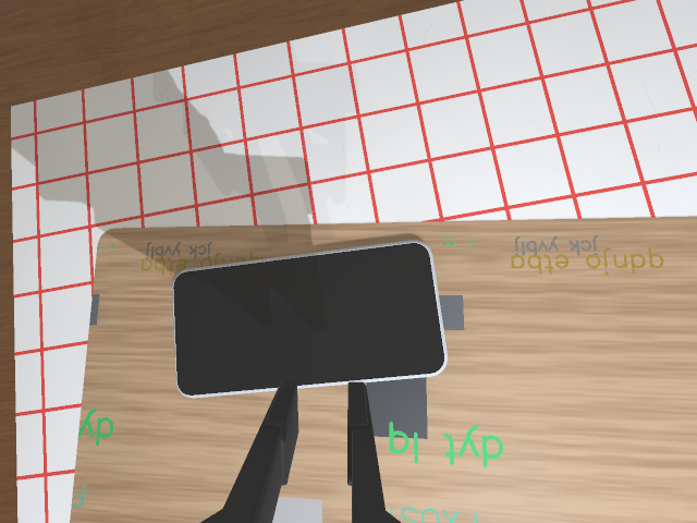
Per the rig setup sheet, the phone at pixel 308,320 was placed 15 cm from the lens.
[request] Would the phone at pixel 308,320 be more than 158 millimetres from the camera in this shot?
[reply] no
